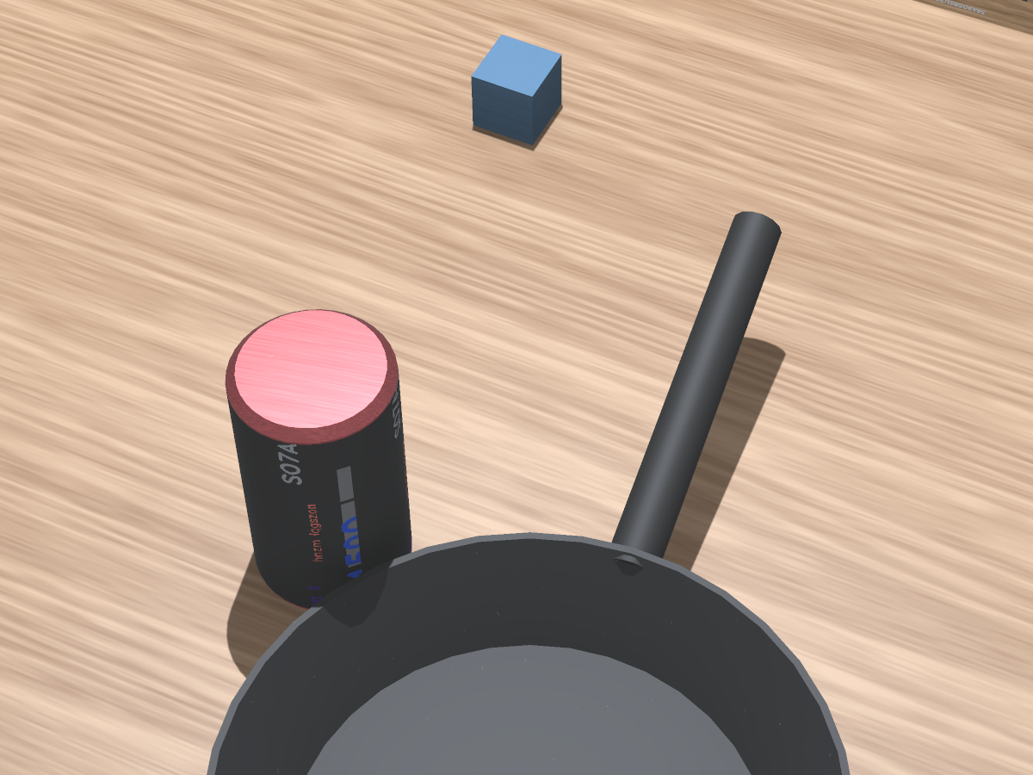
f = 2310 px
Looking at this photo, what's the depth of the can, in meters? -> about 0.866m
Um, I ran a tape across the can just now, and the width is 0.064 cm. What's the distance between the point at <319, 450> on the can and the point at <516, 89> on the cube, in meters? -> about 0.298m
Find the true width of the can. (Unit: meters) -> It looks closer to 0.064m, so I'd double-check that 0.064 cm.
